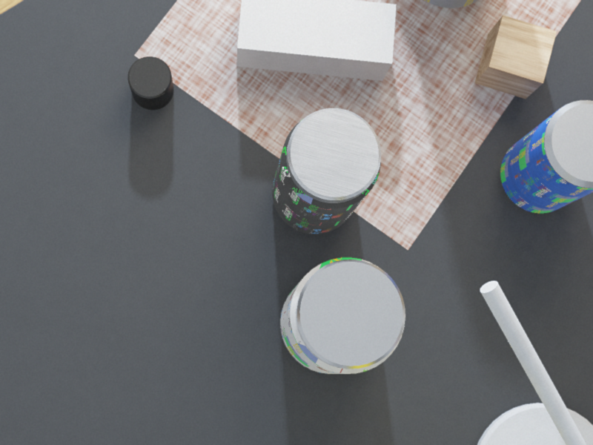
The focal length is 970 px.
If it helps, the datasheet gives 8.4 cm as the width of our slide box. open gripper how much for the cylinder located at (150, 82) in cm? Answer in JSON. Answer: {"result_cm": 3.4}
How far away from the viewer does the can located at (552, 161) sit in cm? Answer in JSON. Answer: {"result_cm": 70.9}
